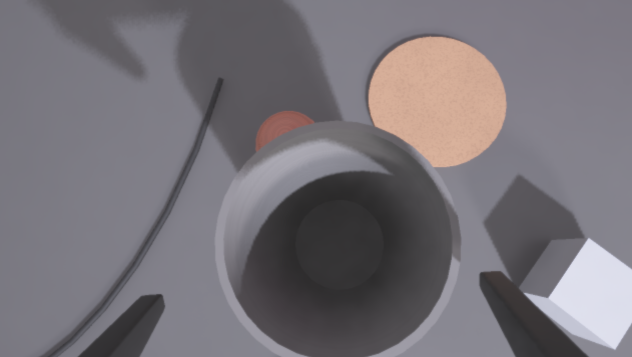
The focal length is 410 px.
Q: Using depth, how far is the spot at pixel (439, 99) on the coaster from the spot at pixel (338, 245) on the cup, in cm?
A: Estimated: 11.4 cm.
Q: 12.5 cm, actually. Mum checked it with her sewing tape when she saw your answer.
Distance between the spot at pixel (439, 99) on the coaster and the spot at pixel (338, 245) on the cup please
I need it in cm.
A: It's 12.5 cm.
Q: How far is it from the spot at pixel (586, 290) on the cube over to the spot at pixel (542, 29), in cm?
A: It comes to 18.9 cm.
